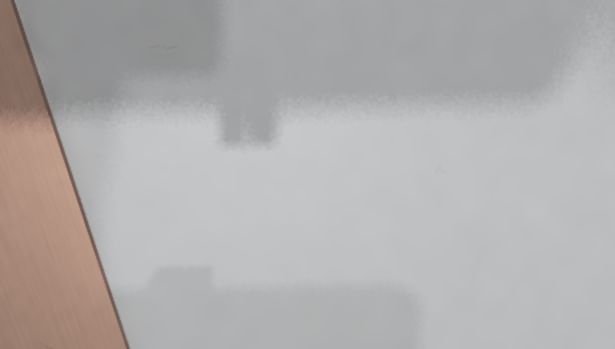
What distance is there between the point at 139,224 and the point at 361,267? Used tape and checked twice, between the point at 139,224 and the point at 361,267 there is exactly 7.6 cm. 7.6 cm, as you mentioned.
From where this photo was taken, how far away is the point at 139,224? 23.2 cm.
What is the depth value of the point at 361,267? It's 24.2 cm away.
